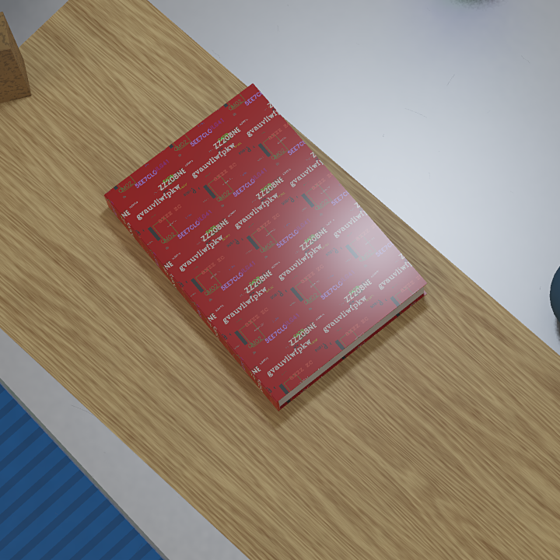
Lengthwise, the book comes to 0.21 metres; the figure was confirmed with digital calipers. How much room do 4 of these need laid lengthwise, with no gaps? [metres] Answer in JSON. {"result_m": 0.84}
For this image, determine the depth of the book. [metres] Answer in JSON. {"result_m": 1.53}
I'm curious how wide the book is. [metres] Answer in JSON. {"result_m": 0.15}
